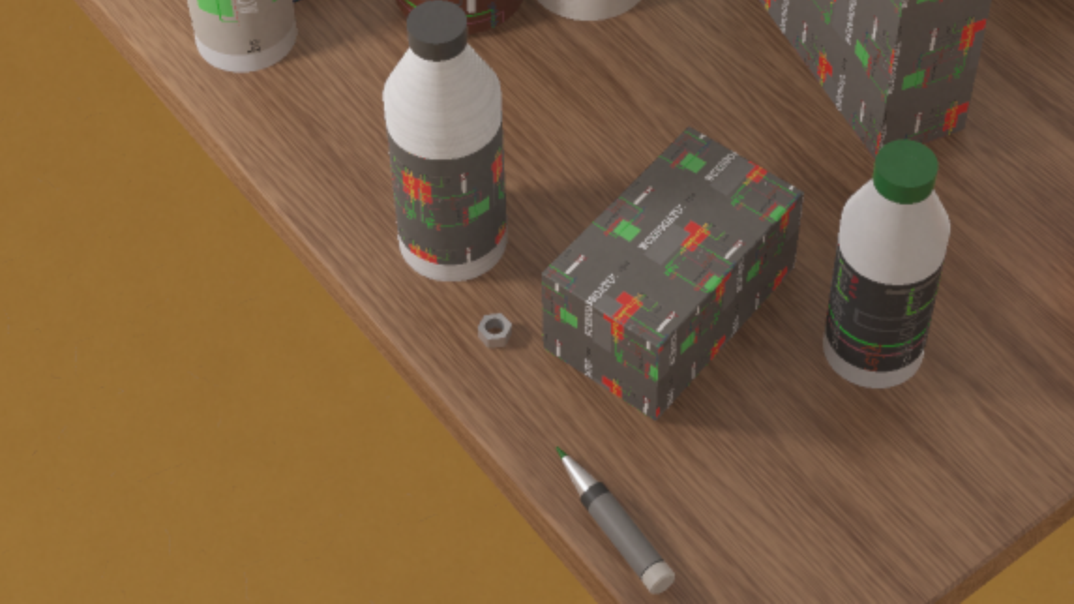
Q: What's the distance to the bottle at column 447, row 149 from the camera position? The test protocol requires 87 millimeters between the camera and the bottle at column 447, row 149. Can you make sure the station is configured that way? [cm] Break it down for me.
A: Real size ~ 5.8 cm
Endpoints: (388, 143), (500, 138)
Size in the image = sqrt((500 - 388)**2 + (143 - 138)**2) = 112 px
Focal length ~ 2100 px
Distance = focal length * real size / size in the image = 2100 * 5.8 / 112 = 108.8 cm
